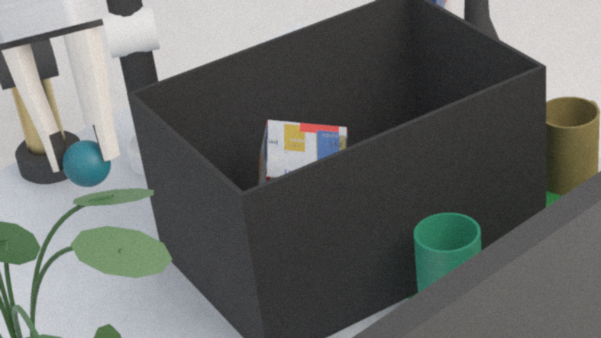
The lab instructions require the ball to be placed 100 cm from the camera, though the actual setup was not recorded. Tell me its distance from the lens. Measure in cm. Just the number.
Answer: 114.7
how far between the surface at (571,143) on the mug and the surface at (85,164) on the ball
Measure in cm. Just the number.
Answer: 62.6
